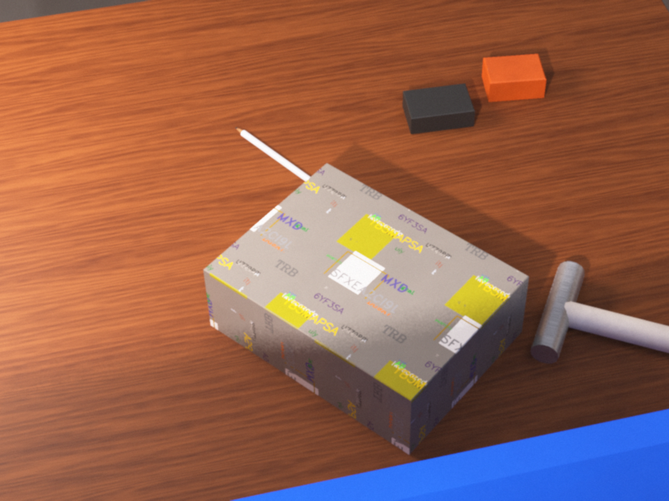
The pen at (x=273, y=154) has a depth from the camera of 1.5 m.
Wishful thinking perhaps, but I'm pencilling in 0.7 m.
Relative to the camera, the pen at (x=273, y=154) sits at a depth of 1.5 m.
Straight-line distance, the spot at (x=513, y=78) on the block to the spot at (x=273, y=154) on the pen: 0.3 m.
